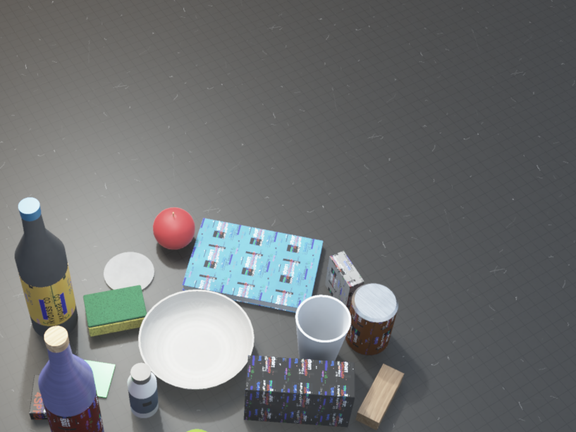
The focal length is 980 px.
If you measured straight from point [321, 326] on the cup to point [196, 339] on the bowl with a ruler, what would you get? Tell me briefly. Looks like 0.21 meters.
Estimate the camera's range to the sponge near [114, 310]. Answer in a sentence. The depth is 1.6 meters.
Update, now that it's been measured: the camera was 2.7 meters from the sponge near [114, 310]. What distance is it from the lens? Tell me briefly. Based on your figure, 2.7 meters.
